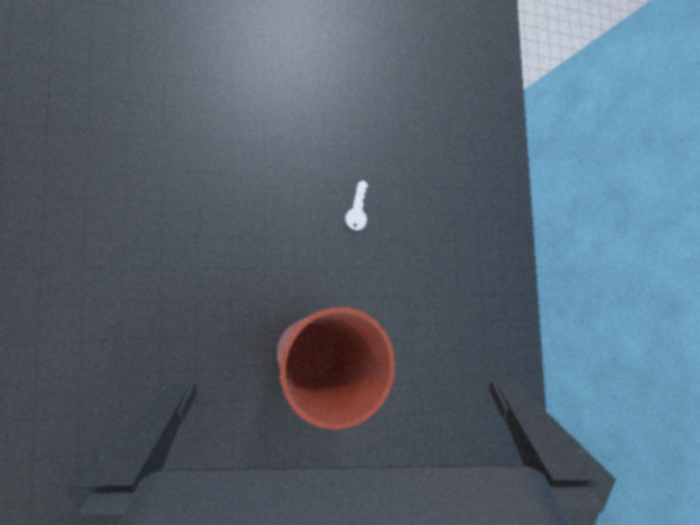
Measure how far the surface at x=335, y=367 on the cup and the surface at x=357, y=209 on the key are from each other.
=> approximately 13.5 centimeters
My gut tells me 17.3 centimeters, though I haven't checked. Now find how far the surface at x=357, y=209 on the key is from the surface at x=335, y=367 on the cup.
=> approximately 13.5 centimeters
